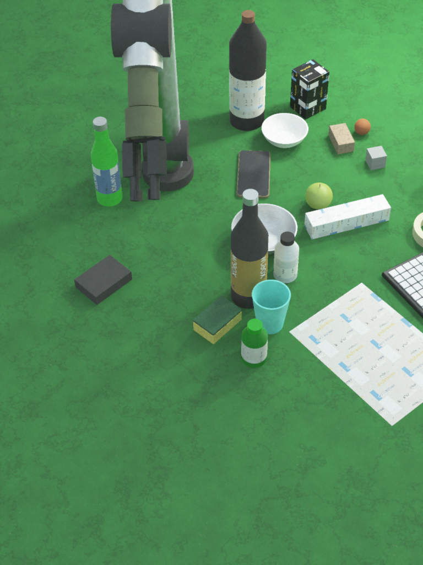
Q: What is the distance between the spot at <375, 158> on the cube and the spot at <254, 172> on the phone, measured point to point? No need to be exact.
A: 0.3 m
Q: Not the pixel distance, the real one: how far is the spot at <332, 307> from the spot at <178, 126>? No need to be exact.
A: 0.5 m
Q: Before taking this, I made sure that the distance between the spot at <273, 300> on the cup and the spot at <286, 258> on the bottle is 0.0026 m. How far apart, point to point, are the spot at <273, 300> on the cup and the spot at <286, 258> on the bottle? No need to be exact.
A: Roughly 0.1 m. The 0.0026 m figure must have the wrong number or unit.
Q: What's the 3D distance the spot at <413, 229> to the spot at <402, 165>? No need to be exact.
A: 0.2 m
